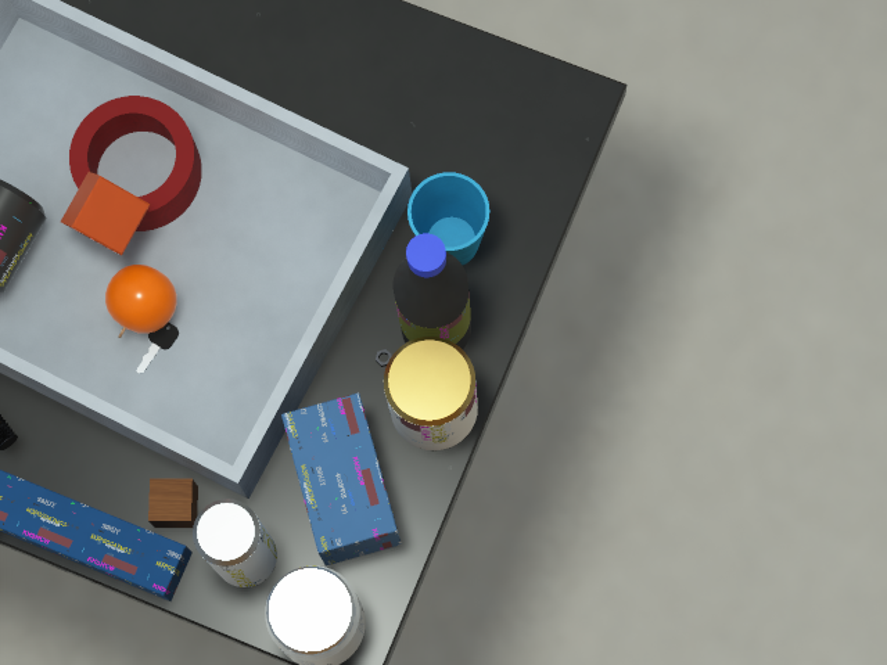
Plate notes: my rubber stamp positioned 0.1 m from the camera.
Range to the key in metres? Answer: Roughly 1.9 m
